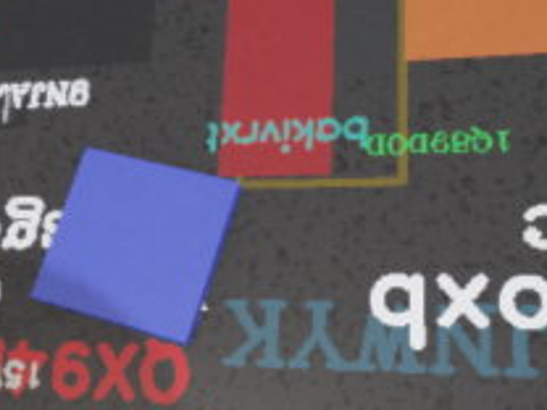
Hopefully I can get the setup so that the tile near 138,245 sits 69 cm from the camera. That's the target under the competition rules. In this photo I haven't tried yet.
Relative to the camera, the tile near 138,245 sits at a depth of 26 cm.
